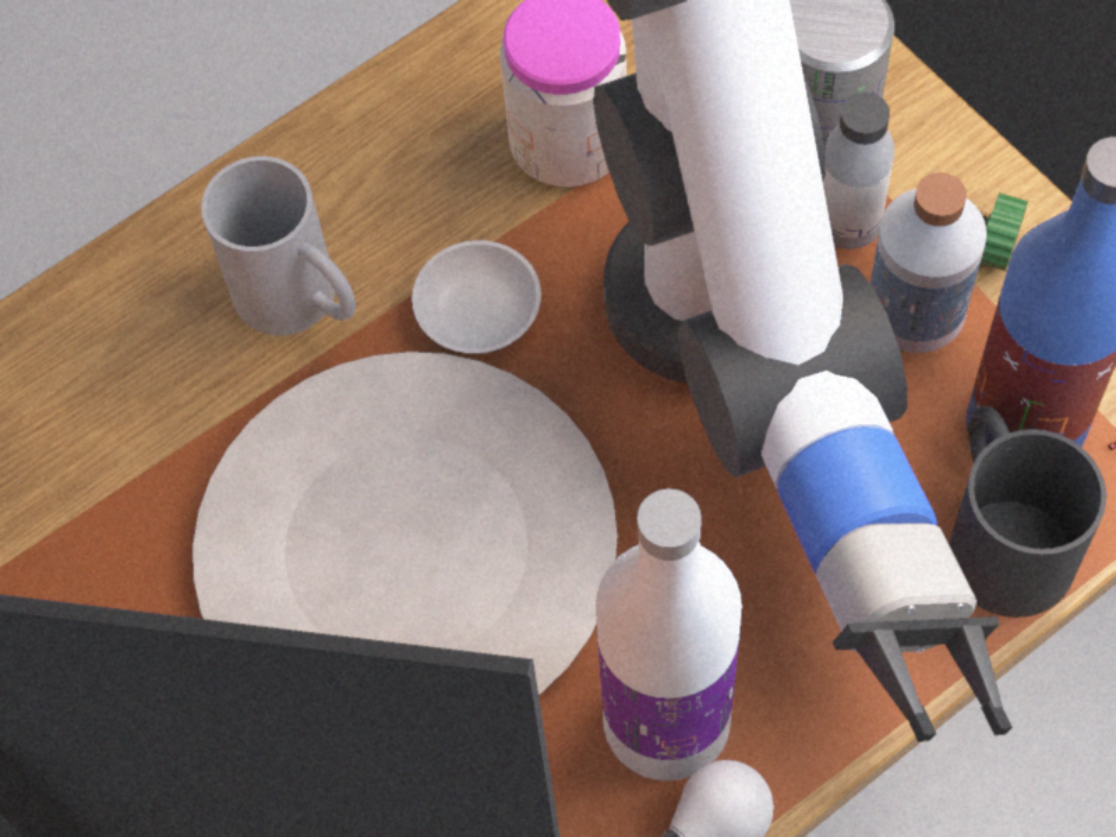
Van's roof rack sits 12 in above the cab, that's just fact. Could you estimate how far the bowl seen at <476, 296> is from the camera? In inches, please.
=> Roughly 56 in from the viewpoint.
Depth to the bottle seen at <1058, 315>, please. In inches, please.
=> About 47 in.
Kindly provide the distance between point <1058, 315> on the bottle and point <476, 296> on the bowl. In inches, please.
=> About 16 in.
